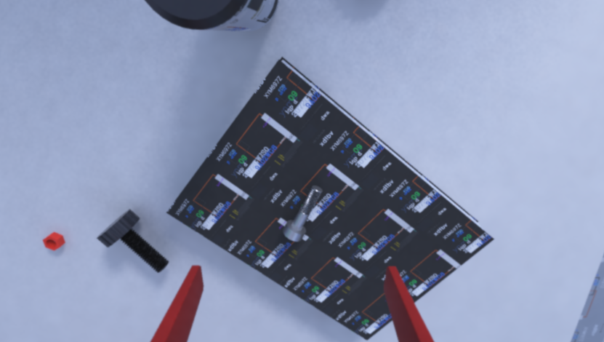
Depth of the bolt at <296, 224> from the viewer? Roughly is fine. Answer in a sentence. The distance from the camera to the bolt at <296, 224> is 28 centimeters.
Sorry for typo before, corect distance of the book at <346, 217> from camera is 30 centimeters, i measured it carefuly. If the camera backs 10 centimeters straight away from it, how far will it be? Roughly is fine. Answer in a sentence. Going by the figure you gave, it's 40 centimeters.
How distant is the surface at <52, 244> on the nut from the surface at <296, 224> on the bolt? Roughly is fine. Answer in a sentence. The direct distance between the surface at <296, 224> on the bolt and the surface at <52, 244> on the nut works out to 27 centimeters.
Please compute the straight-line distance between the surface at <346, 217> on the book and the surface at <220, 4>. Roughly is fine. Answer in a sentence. The distance from the surface at <346, 217> on the book to the surface at <220, 4> is 21 centimeters.
